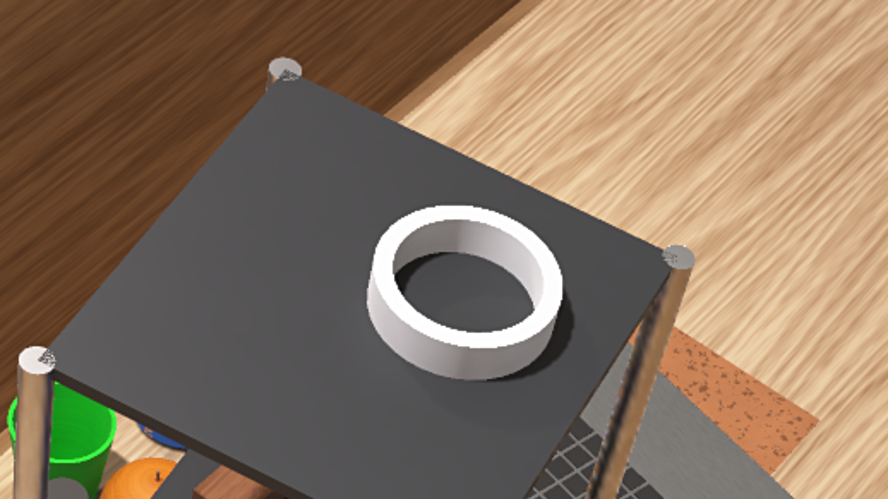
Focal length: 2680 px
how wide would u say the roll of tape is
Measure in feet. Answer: 0.3
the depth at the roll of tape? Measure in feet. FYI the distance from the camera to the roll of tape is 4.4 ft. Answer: 4.4
